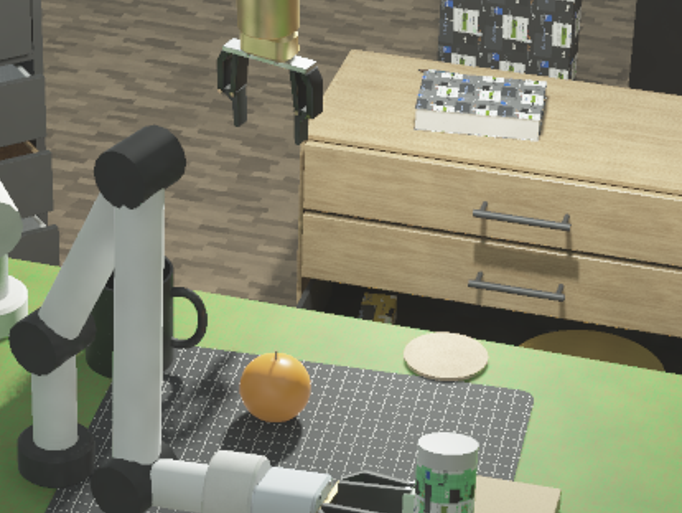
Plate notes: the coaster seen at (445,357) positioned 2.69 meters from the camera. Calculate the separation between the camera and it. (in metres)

2.69

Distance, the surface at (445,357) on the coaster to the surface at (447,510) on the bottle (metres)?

0.48

